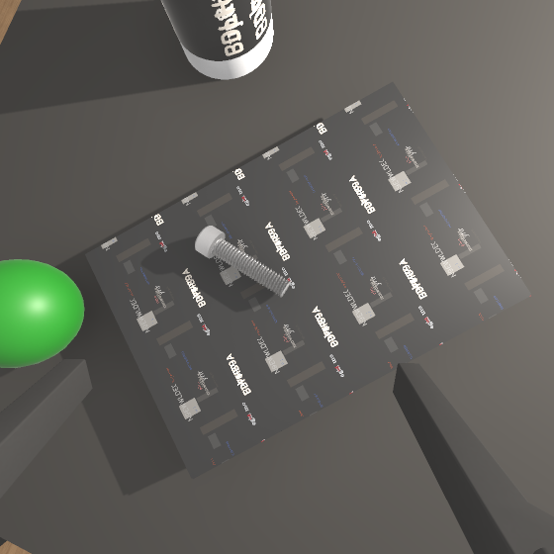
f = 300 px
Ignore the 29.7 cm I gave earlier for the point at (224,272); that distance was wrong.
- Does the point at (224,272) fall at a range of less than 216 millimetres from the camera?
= yes
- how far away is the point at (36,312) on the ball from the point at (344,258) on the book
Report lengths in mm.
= 153
